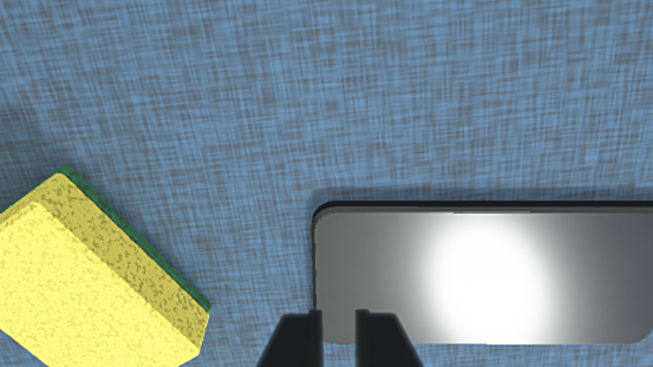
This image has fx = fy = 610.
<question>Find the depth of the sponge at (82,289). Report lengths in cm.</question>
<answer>The camera is 23.5 cm from the sponge at (82,289).</answer>
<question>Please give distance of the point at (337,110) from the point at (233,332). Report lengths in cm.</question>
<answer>Just about 12.3 cm.</answer>
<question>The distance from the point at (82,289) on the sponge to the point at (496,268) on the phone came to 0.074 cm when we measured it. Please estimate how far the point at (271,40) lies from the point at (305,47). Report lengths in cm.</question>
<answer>Just about 1.3 cm.</answer>
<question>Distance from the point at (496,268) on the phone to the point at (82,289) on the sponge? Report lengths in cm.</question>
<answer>Roughly 16.8 cm. The 0.074 cm figure must have the wrong number or unit.</answer>
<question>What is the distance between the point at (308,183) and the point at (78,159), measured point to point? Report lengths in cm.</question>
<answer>About 9.3 cm apart.</answer>
